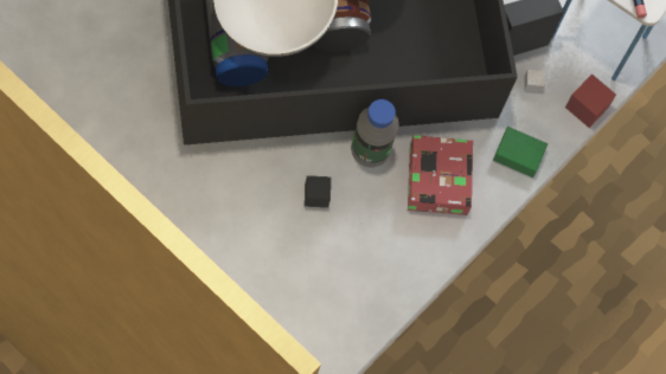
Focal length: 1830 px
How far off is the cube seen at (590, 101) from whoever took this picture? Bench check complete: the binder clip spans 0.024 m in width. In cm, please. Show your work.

Real size ≈ 5.1 cm
Endpoints: (577, 116), (604, 84)
Size in pixels = √((604 − 577)² + (116 − 84)²) = 42 px
Depth = focal length × real size / size in pixels = 1830 × 5.1 / 42 = 222.2 cm
